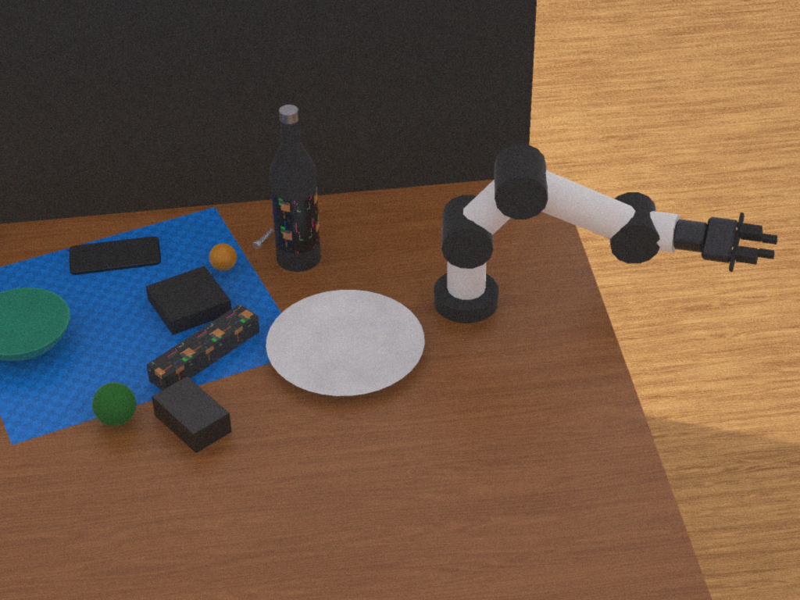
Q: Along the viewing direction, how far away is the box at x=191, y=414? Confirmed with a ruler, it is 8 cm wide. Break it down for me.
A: Physical size ≈ 8.0 cm (given)
Endpoints: (174, 432), (208, 395)
Size in the image = √((208 - 174)² + (432 - 395)²) = 50 px
Focal length ≈ 1550 px
Depth = focal length · physical size / size in the image = 1550 · 8.0 / 50 = 248.0 cm
